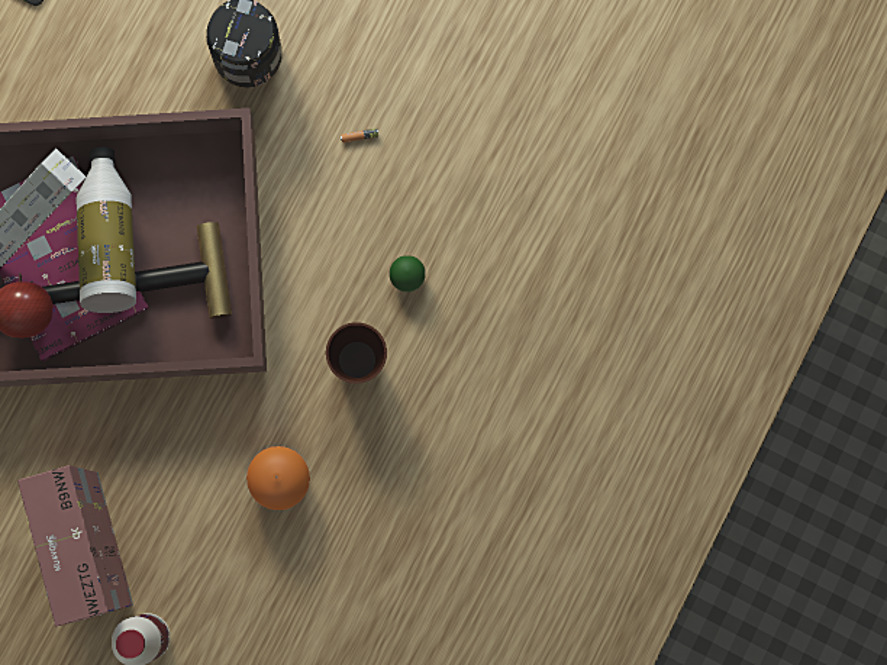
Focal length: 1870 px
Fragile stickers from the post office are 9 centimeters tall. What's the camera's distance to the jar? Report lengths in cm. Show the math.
Real size ≈ 8.1 cm
Edge pixels: (210, 54), (278, 31)
Size in pixels = √((278 - 210)² + (54 - 31)²) = 72 px
Depth = focal length × real size / size in pixels = 1870 × 8.1 / 72 = 210.4 cm
